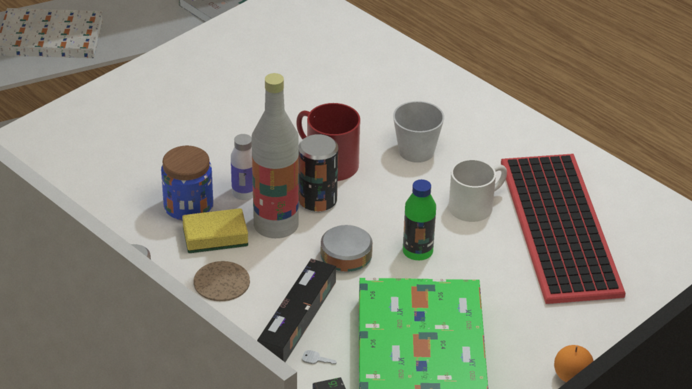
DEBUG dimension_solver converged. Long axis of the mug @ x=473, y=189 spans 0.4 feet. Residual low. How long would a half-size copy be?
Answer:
0.2 feet.
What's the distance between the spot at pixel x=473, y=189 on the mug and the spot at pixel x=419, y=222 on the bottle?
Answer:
0.5 feet.
